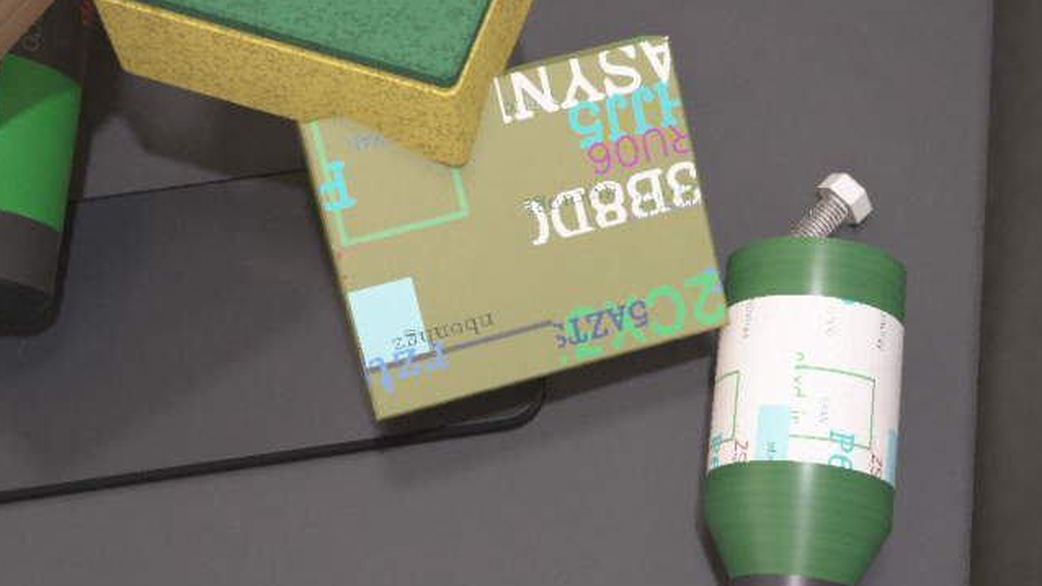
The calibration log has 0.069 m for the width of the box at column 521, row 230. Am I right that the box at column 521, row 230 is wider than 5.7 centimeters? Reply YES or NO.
YES
